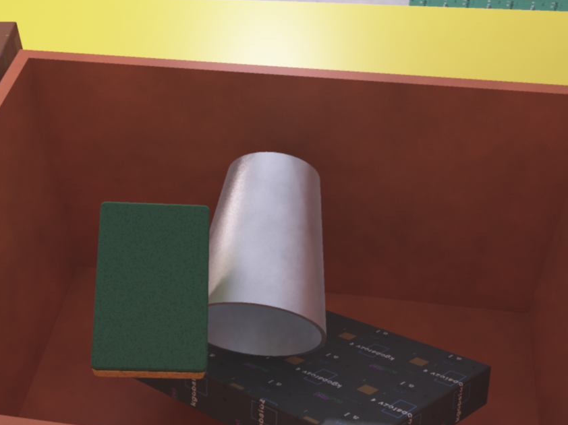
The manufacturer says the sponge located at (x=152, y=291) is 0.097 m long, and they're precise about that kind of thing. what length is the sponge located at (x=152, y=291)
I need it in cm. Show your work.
Physical span ≈ 9.7 cm (from the question)
So the length is 9.7 cm.
